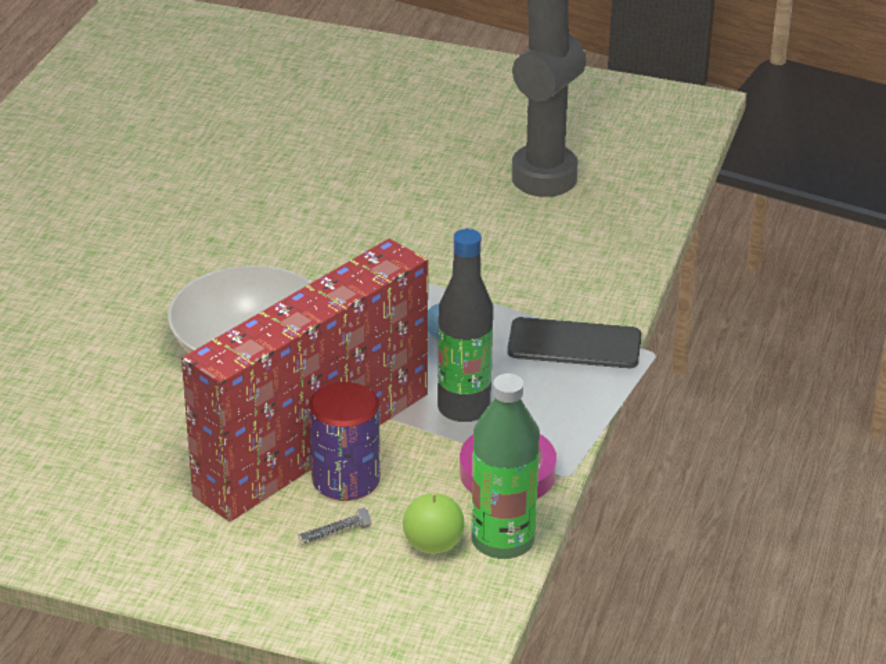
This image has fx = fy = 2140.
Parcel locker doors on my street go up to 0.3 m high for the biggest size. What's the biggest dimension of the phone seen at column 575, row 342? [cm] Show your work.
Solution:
Distance: about 250.1 cm
Opposite edges: (509, 336), (639, 348)
Apparent span = sqrt((639 - 509)^2 + (348 - 336)^2) = 131 px
Real span = distance * apparent span / focal length = 250.1 * 131 / 2140 = 15.3 cm
